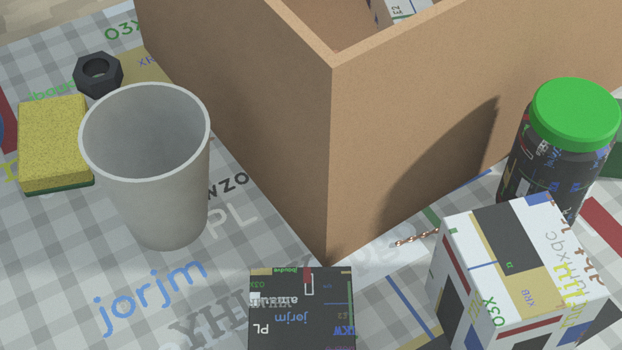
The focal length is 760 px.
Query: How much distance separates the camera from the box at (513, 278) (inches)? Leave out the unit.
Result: 18.5
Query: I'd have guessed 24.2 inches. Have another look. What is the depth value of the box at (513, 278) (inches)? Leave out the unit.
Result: 18.5
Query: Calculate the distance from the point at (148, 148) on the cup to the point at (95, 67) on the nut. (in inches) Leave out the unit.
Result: 6
